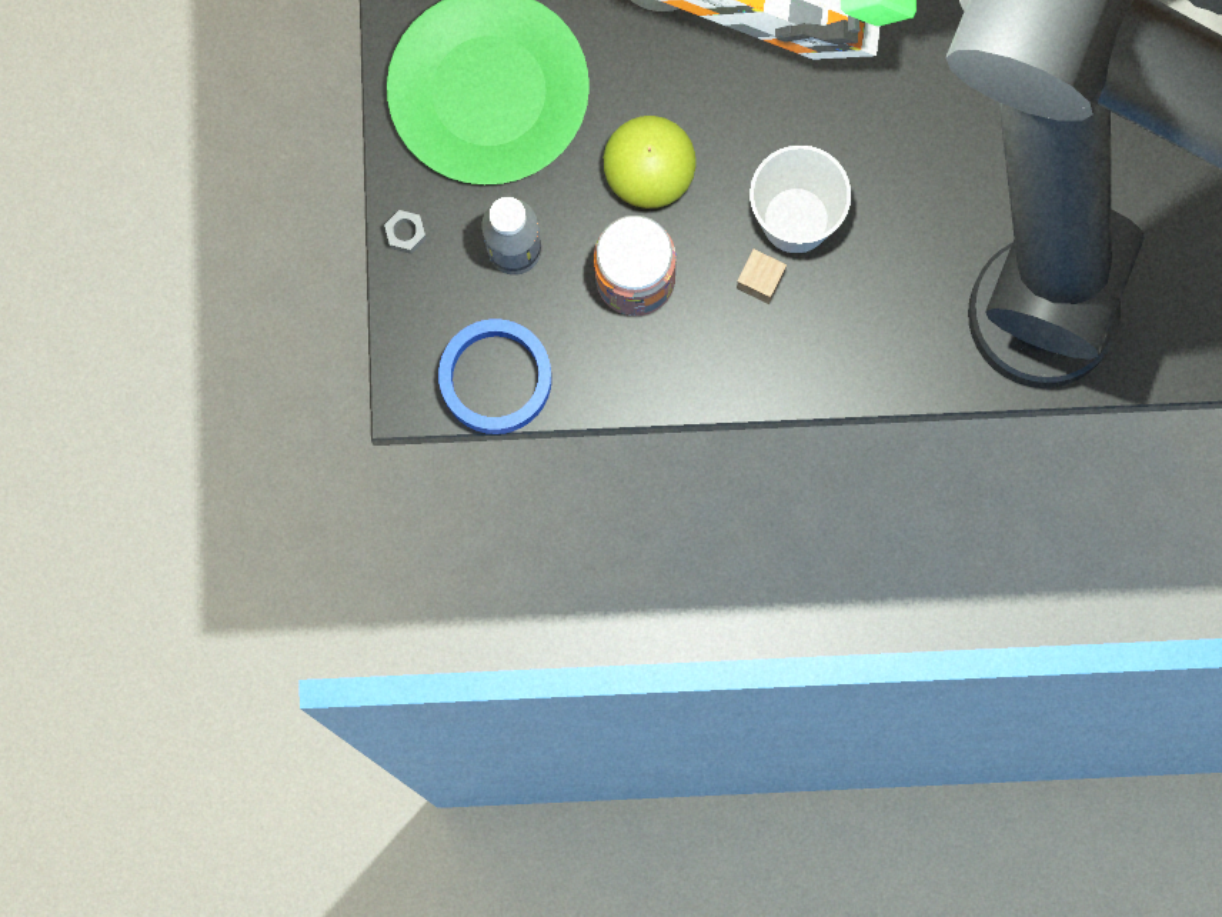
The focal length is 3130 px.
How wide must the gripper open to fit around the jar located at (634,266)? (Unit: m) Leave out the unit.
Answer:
0.07
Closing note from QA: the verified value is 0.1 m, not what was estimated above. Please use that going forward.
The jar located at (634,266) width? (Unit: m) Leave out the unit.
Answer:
0.1
